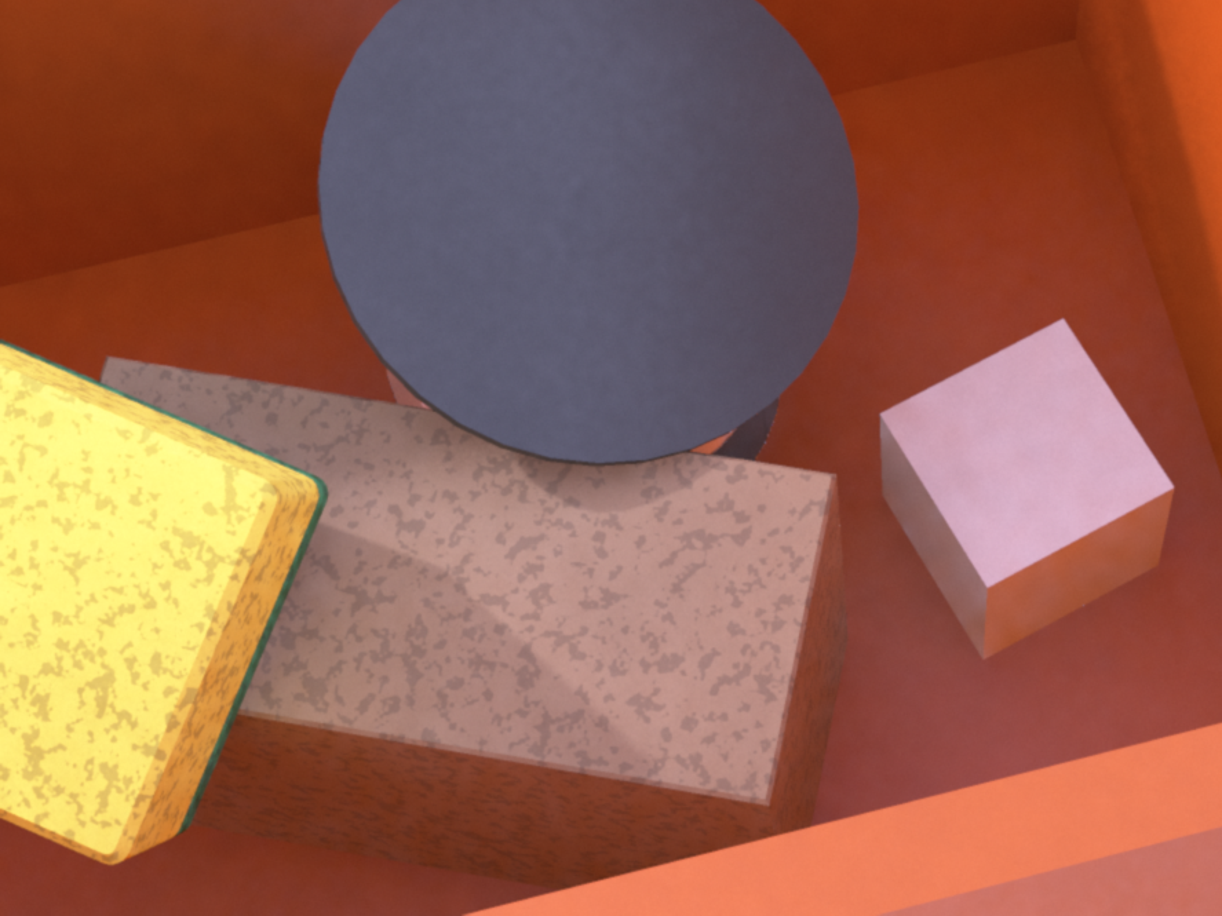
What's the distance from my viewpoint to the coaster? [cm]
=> About 54 centimeters
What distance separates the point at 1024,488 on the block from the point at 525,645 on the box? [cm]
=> About 11.7 centimeters
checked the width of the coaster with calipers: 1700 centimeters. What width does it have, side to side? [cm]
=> It looks closer to 10.2 centimeters, so I'd double-check that 1700 centimeters.
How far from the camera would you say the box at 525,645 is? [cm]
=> About 52.5 centimeters
